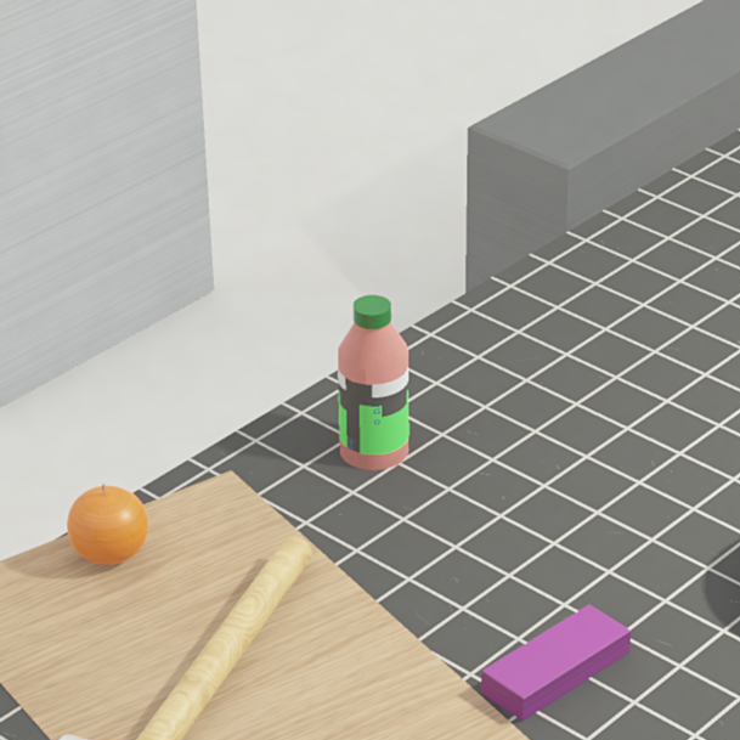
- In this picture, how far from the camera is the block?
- Approx. 1.76 m
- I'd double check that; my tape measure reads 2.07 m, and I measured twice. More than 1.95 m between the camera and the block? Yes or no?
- Yes
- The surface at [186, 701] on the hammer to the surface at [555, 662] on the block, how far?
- Approx. 0.31 m
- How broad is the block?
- Approx. 0.06 m
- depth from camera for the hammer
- Approx. 2.02 m
